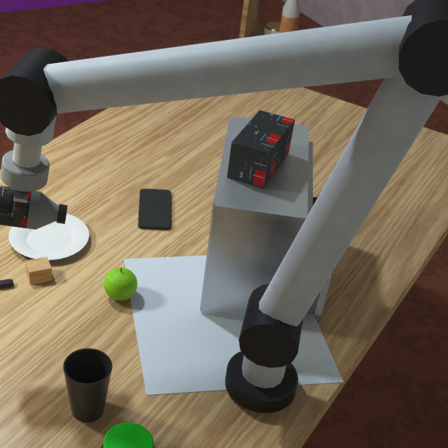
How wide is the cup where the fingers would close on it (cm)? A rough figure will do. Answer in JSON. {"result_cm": 6}
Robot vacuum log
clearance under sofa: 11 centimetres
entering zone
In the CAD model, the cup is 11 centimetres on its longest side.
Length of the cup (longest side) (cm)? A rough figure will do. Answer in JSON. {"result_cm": 11}
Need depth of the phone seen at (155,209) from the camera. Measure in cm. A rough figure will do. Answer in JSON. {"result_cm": 158}
